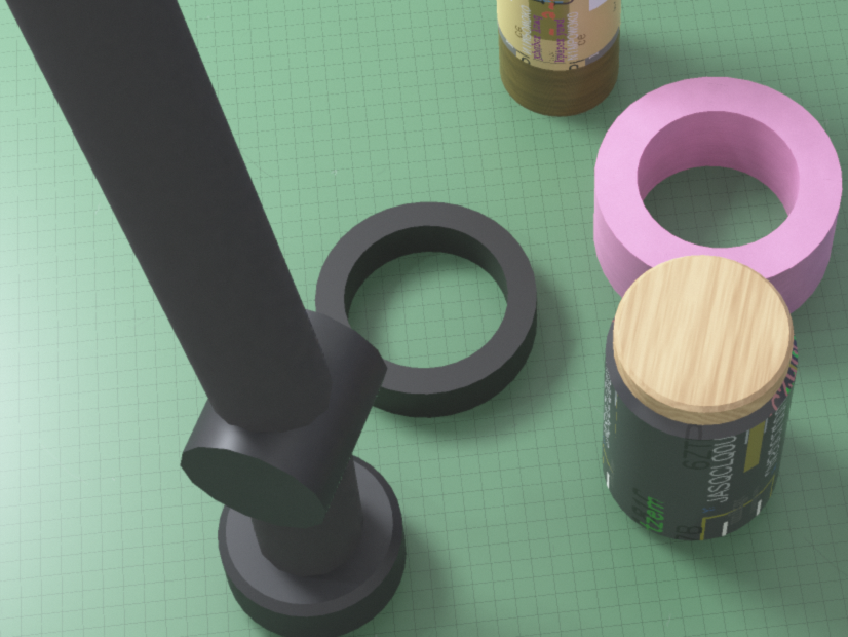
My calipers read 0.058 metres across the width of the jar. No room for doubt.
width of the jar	0.058 metres.
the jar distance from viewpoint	0.715 metres.
